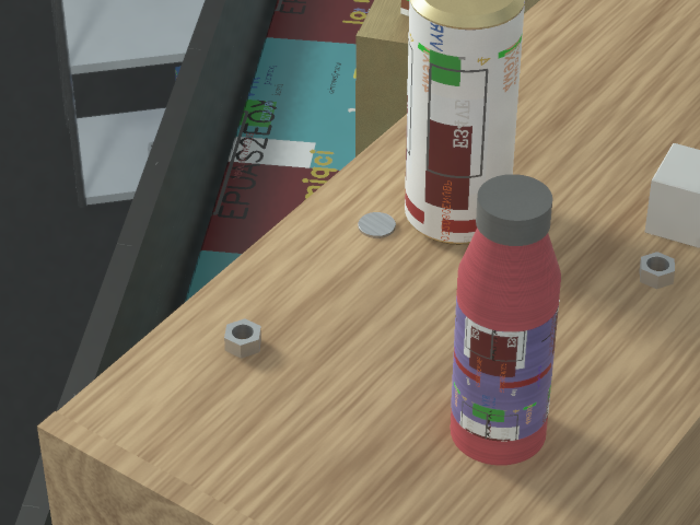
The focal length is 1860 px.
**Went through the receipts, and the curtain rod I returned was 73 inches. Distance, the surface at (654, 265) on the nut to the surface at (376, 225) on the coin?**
5.5 inches.

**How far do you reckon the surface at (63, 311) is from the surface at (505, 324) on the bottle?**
78.8 inches.

